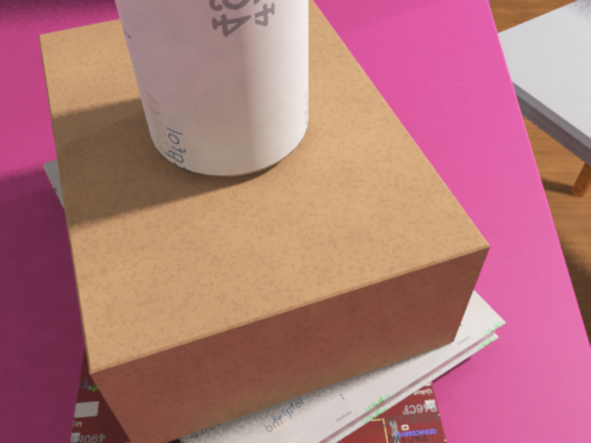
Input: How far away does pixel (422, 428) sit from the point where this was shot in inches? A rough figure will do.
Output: Approx. 10 inches.
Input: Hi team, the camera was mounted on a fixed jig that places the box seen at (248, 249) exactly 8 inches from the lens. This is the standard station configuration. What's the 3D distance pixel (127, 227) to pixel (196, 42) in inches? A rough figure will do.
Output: Approx. 3 inches.
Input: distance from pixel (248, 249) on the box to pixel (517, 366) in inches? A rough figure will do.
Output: Approx. 6 inches.
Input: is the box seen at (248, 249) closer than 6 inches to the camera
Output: No.
